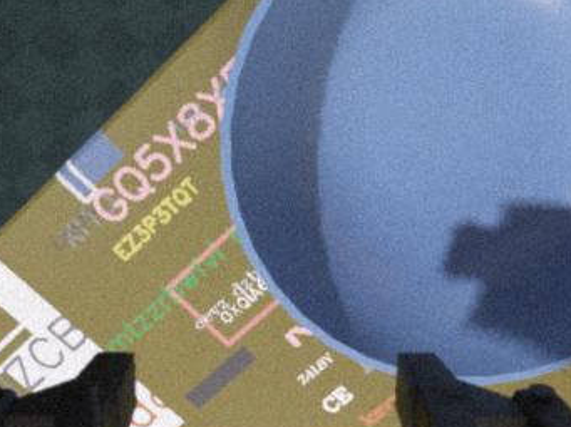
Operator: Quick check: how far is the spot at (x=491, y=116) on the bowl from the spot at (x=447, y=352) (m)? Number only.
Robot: 0.085
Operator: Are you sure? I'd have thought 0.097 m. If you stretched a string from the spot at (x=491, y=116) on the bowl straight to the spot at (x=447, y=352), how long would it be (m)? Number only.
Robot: 0.085
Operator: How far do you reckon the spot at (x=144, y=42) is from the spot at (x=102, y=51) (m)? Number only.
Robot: 0.062
